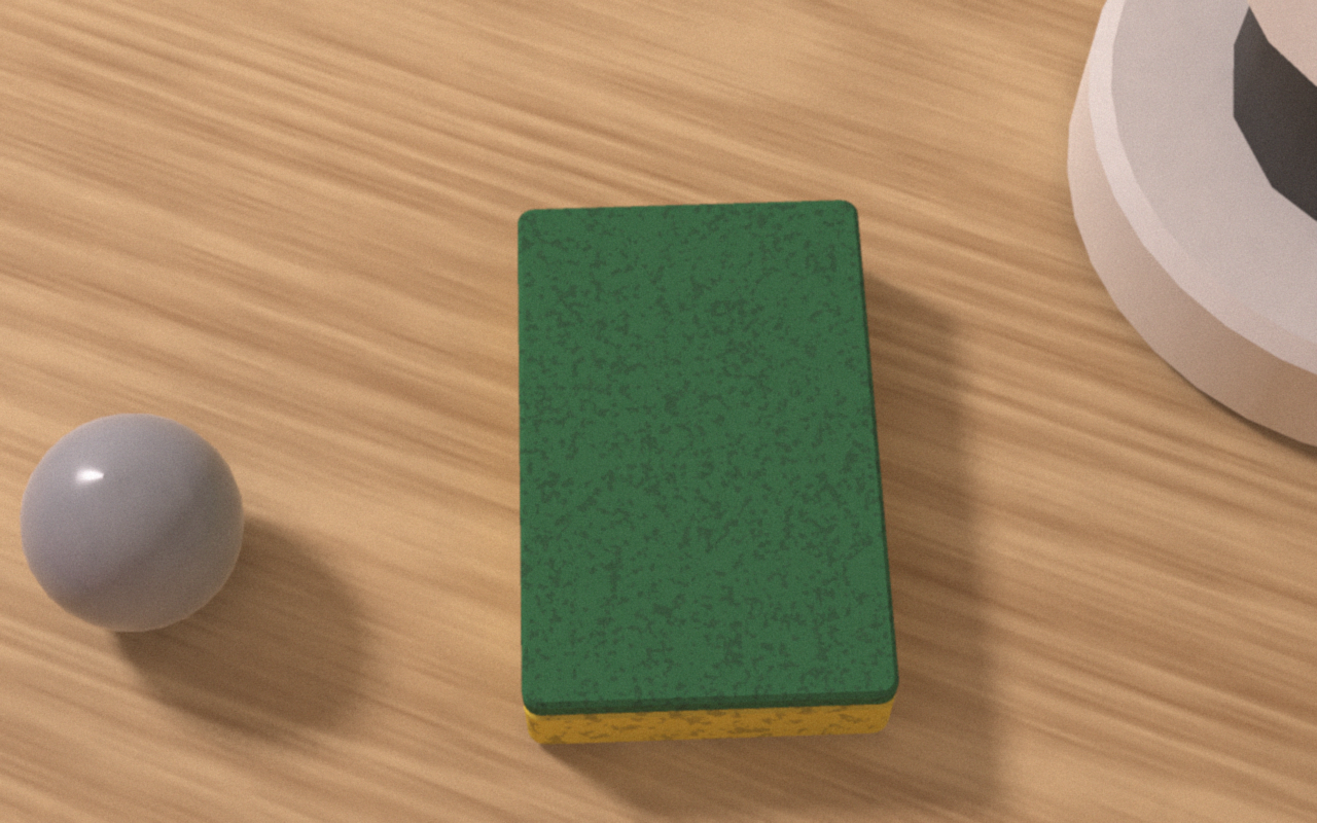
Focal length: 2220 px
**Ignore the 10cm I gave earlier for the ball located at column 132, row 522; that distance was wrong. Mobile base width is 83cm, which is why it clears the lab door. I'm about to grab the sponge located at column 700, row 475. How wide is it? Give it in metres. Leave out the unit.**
0.071

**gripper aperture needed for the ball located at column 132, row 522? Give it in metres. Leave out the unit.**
0.042

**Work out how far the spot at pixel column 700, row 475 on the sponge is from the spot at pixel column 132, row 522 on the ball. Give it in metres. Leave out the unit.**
0.109

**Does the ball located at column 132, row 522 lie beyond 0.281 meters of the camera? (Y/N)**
Y

